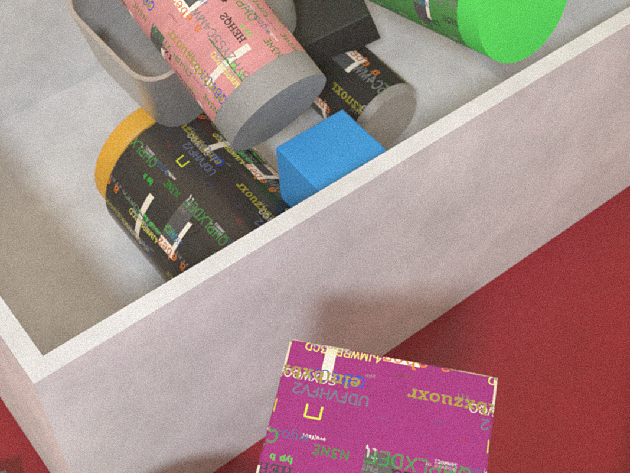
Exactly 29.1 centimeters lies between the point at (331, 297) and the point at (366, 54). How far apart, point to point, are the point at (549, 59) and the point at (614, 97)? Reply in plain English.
It comes to 10.9 centimeters.

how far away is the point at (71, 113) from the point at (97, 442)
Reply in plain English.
I get 41.4 centimeters.

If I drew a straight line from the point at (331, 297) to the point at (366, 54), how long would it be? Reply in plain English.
I get 29.1 centimeters.

